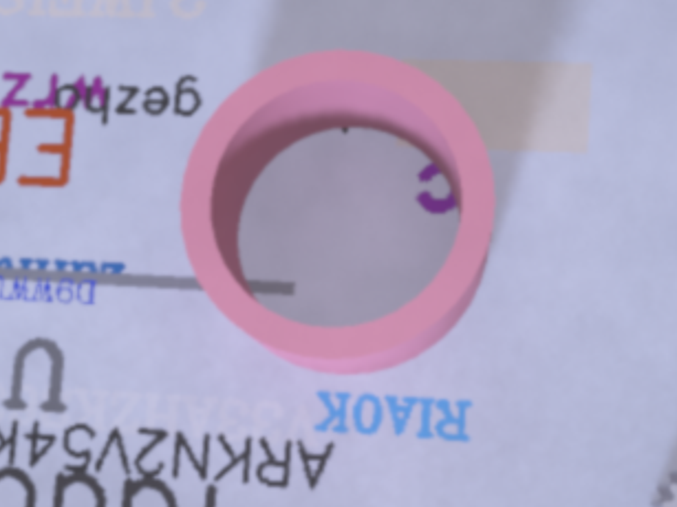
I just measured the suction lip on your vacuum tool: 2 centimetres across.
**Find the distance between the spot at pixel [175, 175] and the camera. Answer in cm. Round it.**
approx. 42 centimetres

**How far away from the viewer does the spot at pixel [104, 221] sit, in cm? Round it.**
approx. 41 centimetres

